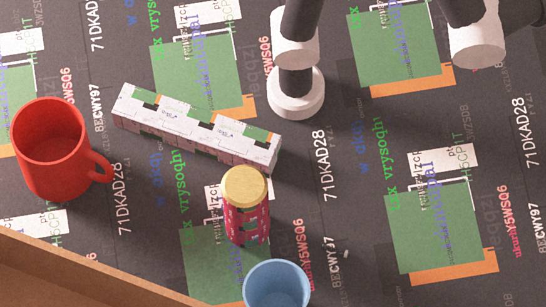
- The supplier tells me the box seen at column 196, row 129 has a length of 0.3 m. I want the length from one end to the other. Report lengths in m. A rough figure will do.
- 0.3 m
